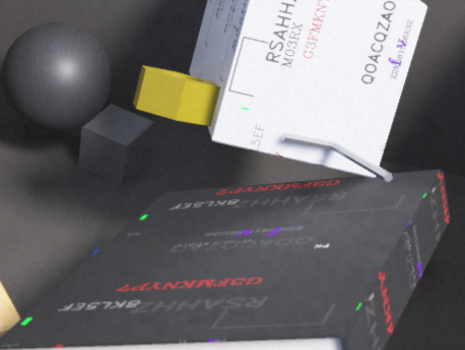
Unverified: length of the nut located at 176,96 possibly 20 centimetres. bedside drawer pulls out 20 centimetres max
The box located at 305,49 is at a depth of 57.5 centimetres.
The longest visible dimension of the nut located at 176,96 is 3.4 centimetres.
